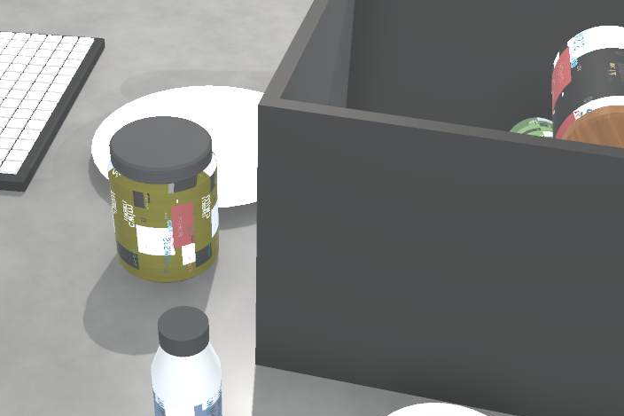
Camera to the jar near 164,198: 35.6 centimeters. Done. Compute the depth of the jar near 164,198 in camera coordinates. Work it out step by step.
Depth ≈ 35.6 cm (your figure)
Answer: 35.6 cm
